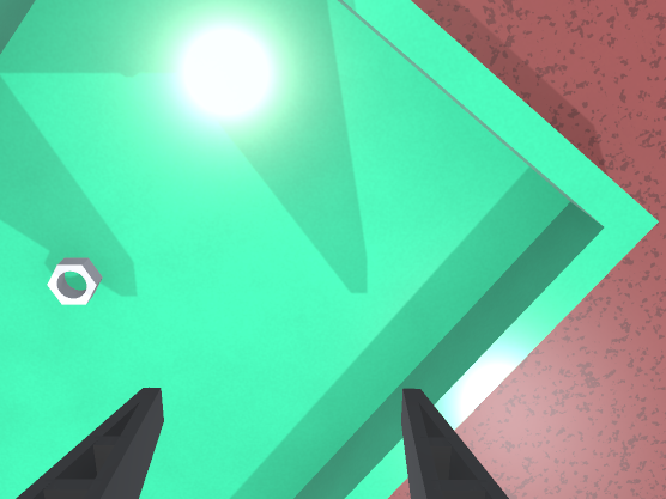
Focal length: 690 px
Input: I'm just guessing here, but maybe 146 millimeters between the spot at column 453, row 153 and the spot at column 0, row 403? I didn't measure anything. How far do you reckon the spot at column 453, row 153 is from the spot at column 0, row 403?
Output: Estimated: 127 millimeters.
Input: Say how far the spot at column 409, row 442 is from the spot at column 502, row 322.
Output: It comes to 37 millimeters.
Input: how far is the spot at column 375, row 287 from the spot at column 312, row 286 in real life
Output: It comes to 15 millimeters.
